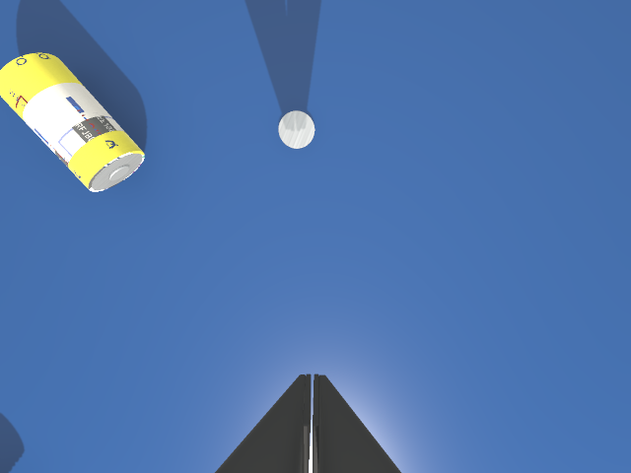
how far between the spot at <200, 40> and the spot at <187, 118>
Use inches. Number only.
1.6
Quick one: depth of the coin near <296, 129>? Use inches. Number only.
7.6
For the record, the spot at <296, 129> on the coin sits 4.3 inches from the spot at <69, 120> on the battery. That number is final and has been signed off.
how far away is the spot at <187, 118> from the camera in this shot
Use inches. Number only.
7.6
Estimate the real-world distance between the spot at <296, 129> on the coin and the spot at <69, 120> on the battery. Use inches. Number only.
4.3
